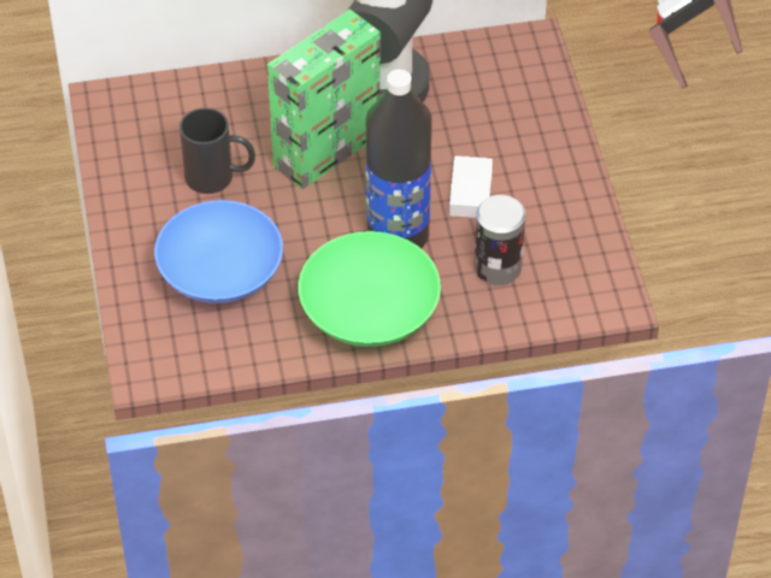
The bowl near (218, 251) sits 3.2 m from the camera.
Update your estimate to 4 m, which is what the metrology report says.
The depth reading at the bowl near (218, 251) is 4 m.
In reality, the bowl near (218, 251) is 0.2 m wide.
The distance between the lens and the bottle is 3.8 m.
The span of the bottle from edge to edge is 0.1 m.
